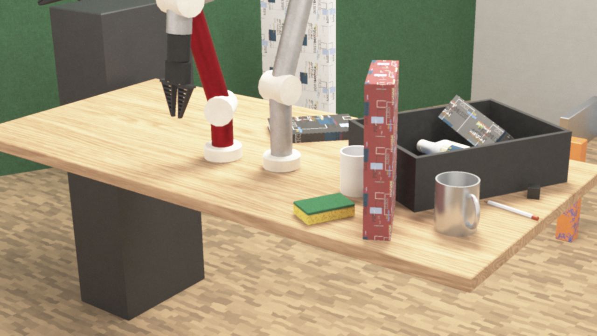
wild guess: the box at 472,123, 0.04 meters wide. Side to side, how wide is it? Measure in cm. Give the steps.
Depth ≈ 204.0 cm
Endpoints: (467, 140), (485, 116)
Span in the image = √((485 − 467)² + (140 − 116)²) = 30 px
Focal length ≈ 890 px
Physical span = depth × span in the image / focal length = 204.0 × 30 / 890 = 6.9 cm
